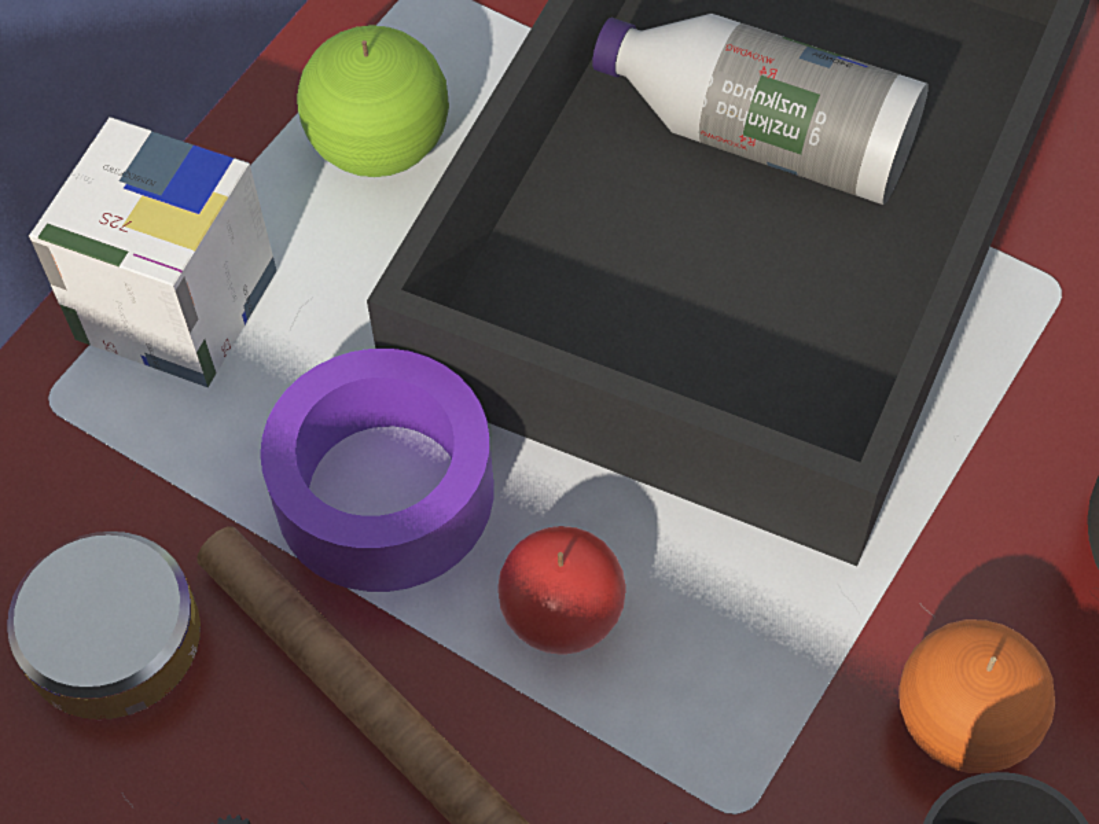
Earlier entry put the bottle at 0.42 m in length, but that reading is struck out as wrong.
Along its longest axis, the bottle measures 0.18 m.
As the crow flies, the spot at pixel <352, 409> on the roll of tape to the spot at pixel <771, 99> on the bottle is 0.27 m.
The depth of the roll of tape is 0.94 m.
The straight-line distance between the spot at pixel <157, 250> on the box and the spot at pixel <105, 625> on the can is 0.18 m.
